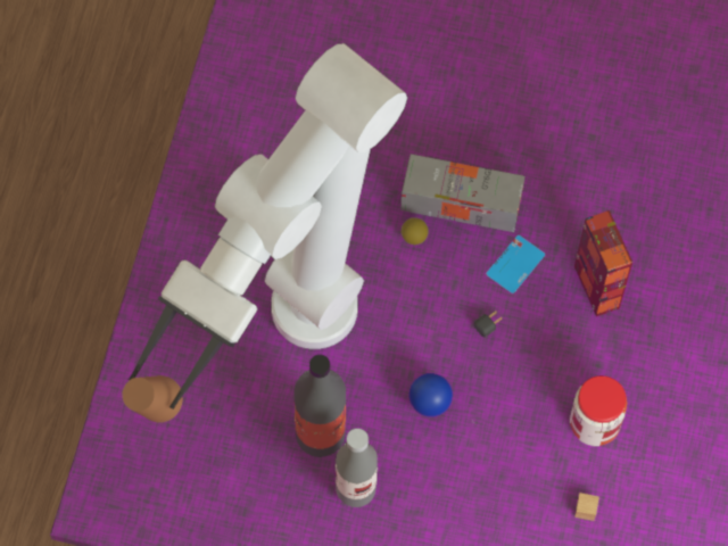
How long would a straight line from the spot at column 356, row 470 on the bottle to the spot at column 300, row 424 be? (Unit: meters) 0.13 m
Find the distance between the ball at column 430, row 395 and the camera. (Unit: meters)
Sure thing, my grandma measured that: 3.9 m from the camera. 3.9 m
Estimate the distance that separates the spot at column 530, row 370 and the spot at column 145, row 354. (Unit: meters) 0.67 m
